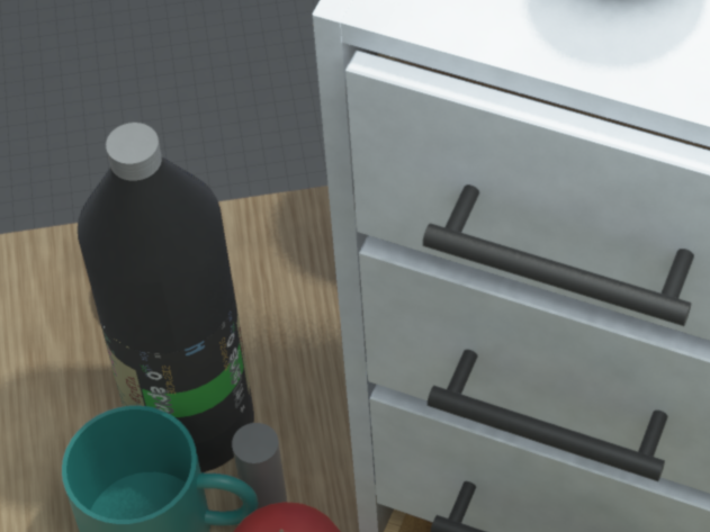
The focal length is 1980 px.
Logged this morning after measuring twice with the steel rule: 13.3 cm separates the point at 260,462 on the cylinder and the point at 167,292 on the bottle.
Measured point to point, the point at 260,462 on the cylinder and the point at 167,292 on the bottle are 13.3 cm apart.
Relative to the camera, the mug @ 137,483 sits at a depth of 118.8 cm.
